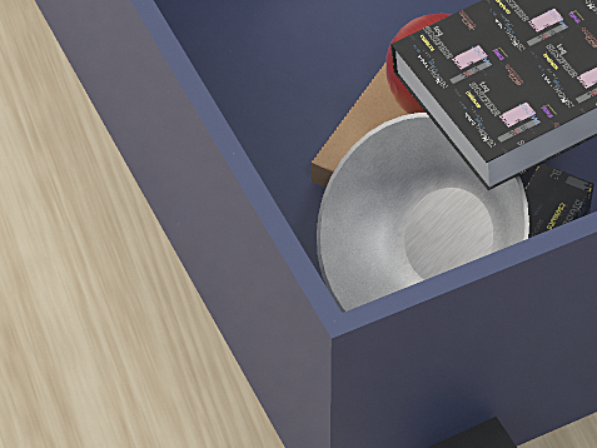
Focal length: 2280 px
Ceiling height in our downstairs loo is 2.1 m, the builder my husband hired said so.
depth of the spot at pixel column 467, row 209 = 1.6 m.
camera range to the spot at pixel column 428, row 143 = 1.6 m.
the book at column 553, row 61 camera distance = 1.5 m.
